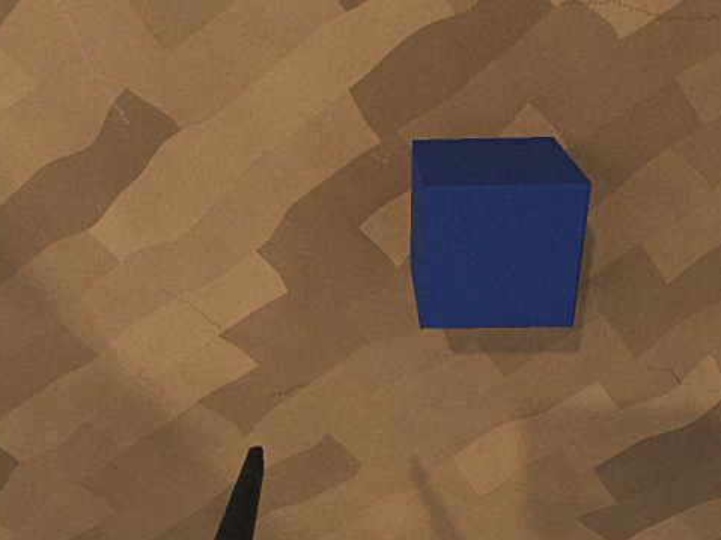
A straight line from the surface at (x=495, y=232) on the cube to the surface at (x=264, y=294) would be 7.1 centimeters long.
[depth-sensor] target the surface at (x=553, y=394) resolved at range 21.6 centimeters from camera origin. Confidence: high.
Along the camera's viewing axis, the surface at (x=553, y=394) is 21.6 centimeters out.
